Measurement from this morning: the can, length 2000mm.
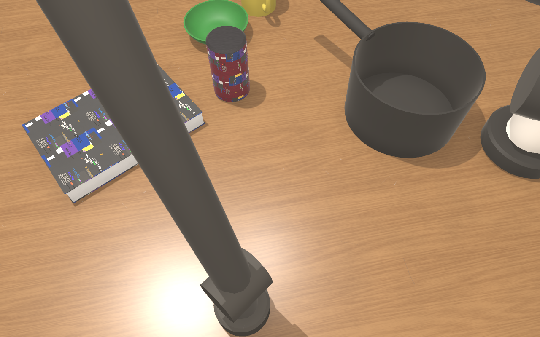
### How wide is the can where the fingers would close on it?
62mm

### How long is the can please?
That 2000mm doesn't fit this picture. I'd estimate 131mm.

